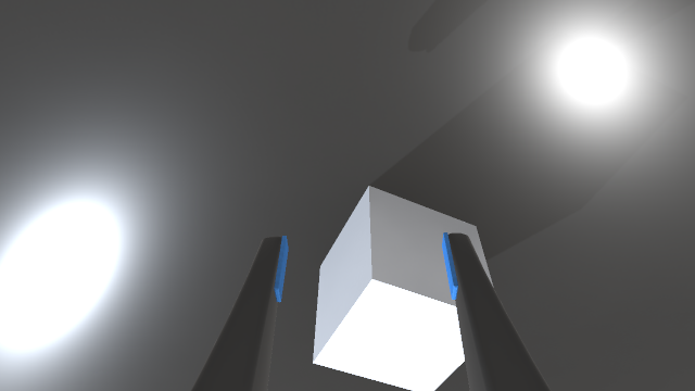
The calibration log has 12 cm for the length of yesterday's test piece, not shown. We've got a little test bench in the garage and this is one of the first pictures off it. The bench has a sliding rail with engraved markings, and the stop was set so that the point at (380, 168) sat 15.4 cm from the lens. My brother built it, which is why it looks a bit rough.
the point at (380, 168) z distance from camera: 15.4 cm
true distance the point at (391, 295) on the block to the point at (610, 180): 8 cm
